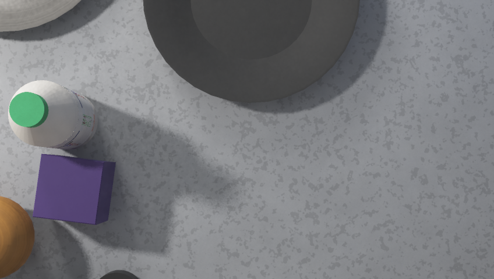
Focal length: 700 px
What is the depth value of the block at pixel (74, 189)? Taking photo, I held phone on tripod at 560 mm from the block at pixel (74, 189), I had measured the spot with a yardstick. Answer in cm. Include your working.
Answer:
Distance = 56.0 cm, as given
So the depth is 56.0 cm.
